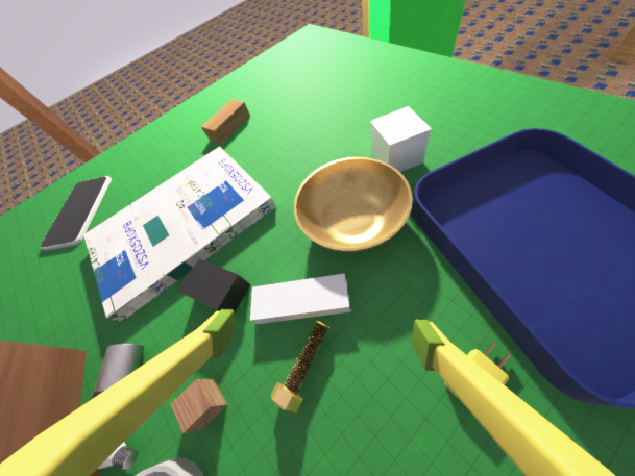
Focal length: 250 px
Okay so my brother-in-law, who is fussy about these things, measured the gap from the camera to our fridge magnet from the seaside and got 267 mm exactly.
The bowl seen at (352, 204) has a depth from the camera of 333 mm.
